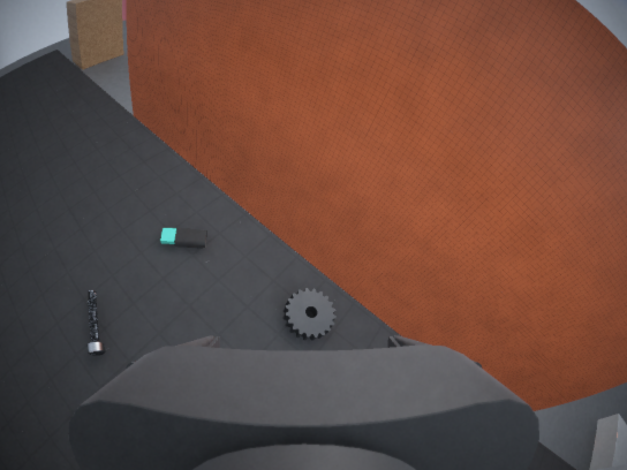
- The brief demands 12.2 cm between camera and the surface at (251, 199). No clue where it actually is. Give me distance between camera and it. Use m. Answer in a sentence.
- Its depth is about 0.872 meters.
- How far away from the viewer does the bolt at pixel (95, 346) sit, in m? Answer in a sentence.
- That's 0.199 meters.
